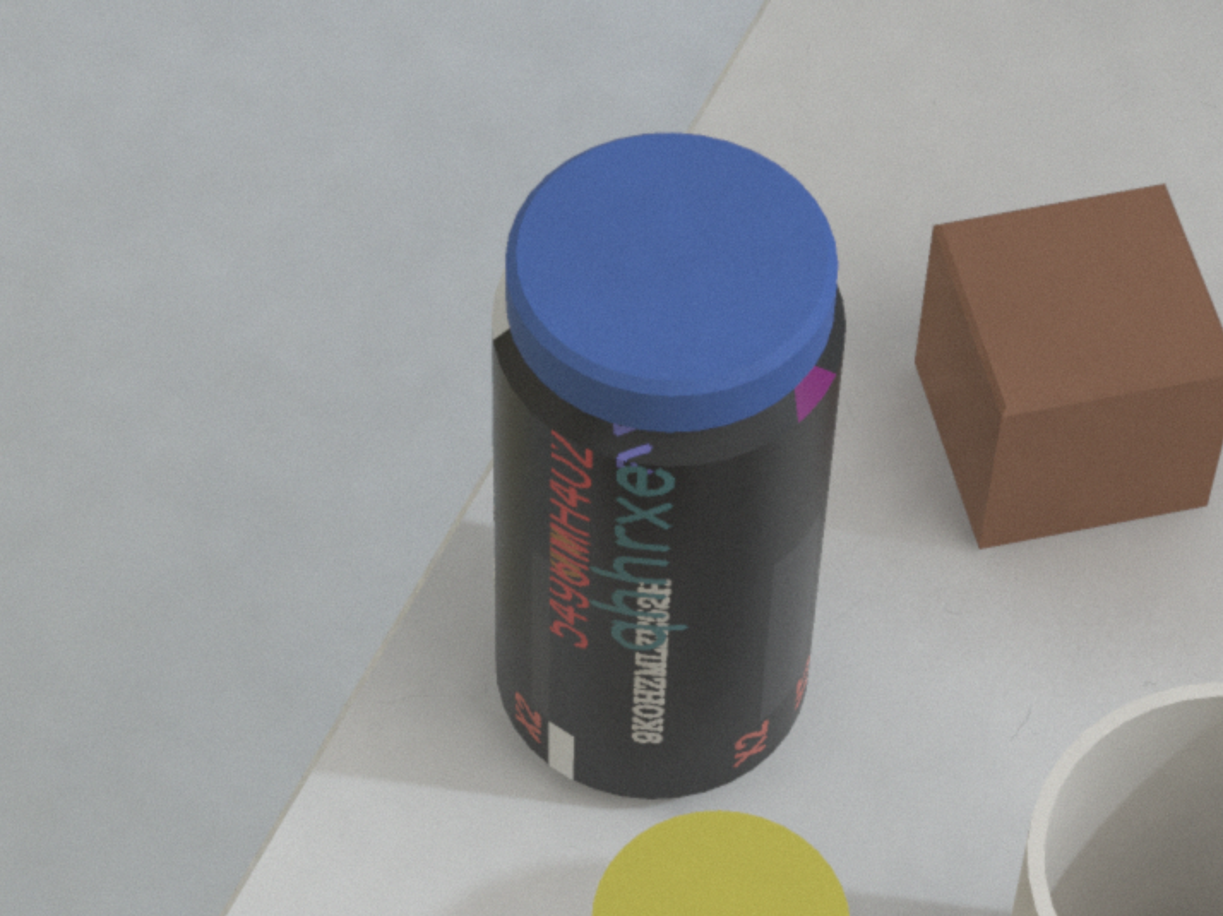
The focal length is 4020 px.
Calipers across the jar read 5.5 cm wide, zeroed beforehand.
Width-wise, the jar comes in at 5.5 cm.
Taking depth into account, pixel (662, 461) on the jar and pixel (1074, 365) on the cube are 12 cm apart.
